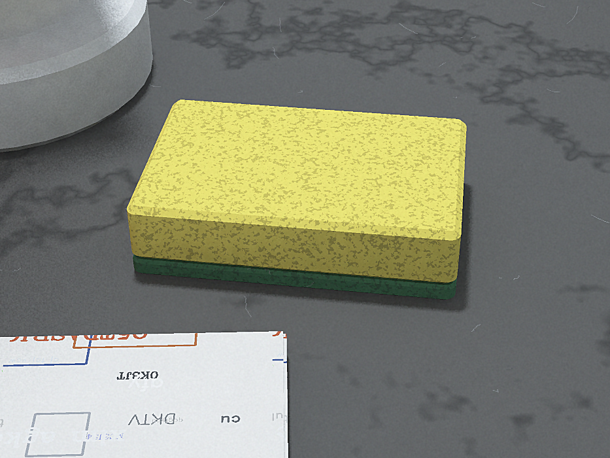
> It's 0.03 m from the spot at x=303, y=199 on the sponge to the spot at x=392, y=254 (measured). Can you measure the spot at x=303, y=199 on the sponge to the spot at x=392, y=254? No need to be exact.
0.03 m
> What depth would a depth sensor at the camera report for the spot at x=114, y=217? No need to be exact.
approx. 0.36 m
